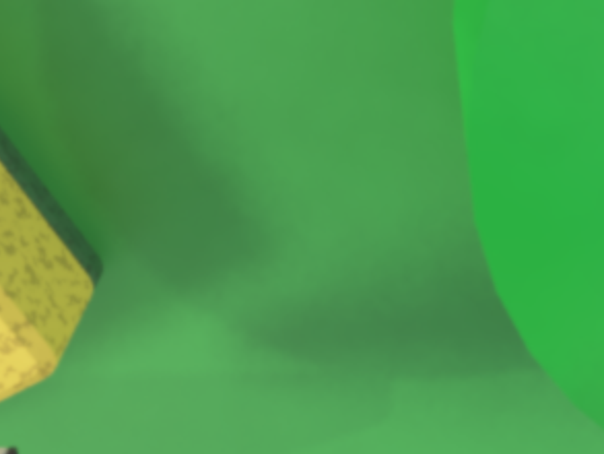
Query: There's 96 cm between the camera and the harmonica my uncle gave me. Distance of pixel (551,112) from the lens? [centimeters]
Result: 12.7
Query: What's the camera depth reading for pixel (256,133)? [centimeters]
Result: 18.4
